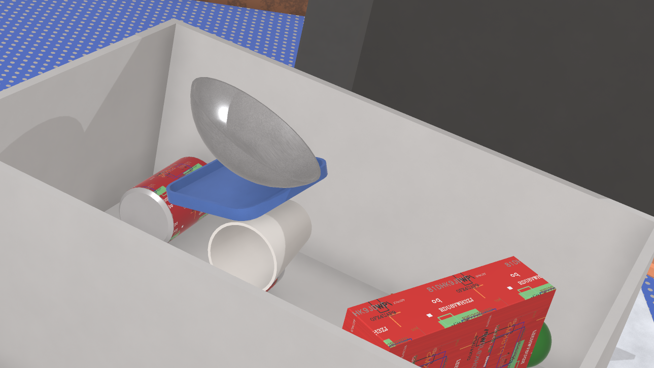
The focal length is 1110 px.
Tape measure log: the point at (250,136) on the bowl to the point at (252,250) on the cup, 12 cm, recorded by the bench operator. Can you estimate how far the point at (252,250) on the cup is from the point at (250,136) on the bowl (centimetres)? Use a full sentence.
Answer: The 3D distance between the point at (250,136) on the bowl and the point at (252,250) on the cup comes to 12 cm.
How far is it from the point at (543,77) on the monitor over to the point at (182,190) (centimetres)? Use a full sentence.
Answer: The direct distance between the point at (543,77) on the monitor and the point at (182,190) works out to 41.9 cm.
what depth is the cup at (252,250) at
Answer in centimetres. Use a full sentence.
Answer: Along the camera's viewing axis, the cup at (252,250) is 116.1 cm out.
